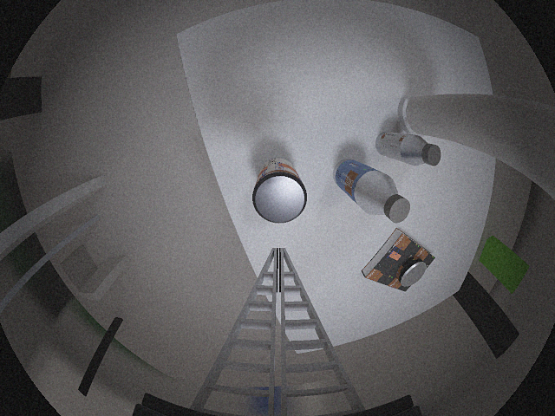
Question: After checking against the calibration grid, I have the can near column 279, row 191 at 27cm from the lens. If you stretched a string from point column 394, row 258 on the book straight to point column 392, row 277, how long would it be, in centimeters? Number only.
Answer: 9.2

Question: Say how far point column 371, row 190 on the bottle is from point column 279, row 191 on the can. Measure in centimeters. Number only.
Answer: 14

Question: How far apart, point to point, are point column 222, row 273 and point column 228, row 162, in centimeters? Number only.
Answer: 147.9

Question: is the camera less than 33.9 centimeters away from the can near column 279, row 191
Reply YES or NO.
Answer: YES

